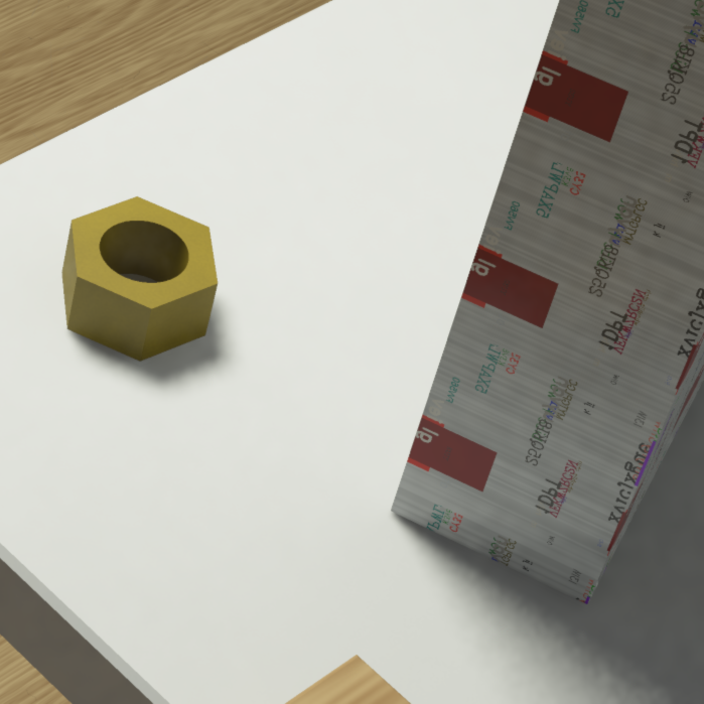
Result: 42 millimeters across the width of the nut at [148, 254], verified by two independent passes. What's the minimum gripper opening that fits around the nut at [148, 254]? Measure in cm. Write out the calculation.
Physical size = 4.2 cm (your figure)
So the width is 4.2 cm.
